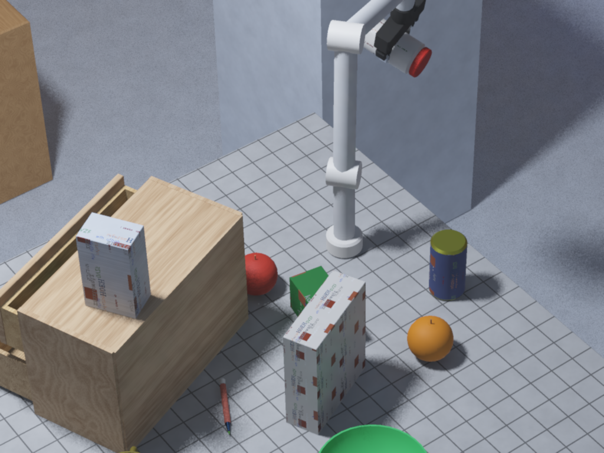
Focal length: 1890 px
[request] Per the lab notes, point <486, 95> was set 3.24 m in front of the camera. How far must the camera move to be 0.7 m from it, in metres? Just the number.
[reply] 2.54
